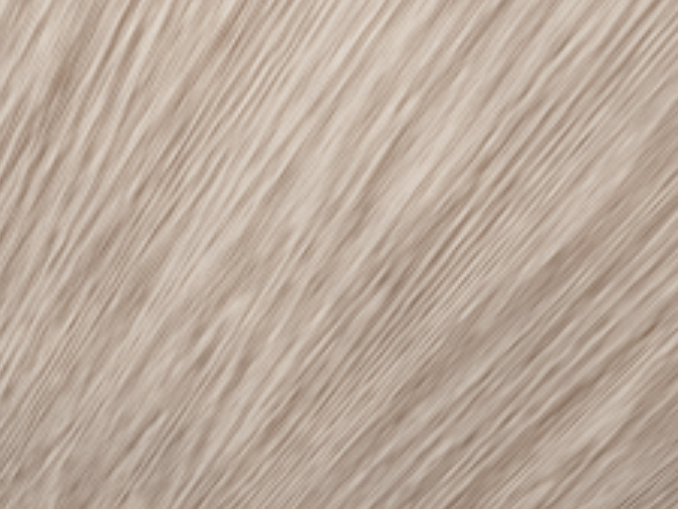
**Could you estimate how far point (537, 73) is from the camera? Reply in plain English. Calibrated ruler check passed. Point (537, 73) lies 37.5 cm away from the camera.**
That's given as 37.5 cm.

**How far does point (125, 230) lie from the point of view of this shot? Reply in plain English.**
The depth is 44.5 cm.

